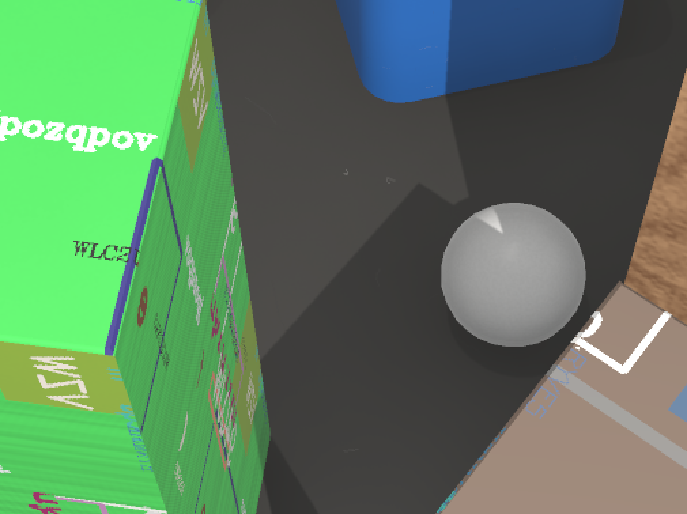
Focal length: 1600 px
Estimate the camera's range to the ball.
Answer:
16.8 inches
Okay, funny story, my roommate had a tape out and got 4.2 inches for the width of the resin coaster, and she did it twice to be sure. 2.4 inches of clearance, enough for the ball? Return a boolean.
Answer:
true
